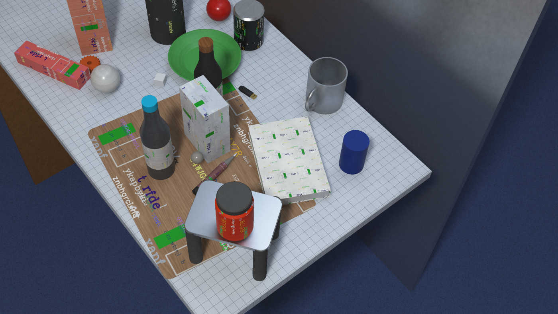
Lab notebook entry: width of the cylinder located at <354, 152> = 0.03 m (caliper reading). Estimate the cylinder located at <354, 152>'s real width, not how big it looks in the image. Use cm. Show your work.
Real size ≈ 3.0 cm (given)
No estimate is needed, so the answer is 3.0 cm.
